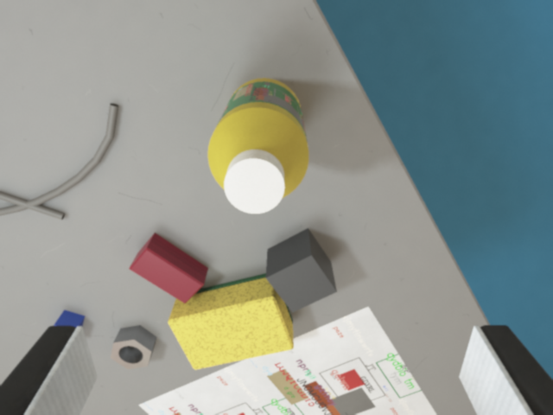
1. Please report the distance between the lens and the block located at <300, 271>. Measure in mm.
334 mm from the camera.
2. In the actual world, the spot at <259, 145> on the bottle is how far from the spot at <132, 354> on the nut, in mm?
Close to 321 mm.
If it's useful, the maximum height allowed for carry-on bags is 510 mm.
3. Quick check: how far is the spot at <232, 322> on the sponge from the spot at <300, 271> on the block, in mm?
Roughly 85 mm in a straight line.
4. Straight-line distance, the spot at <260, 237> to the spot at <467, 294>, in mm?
They're about 213 mm apart.
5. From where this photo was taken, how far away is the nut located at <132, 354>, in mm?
Around 428 mm.
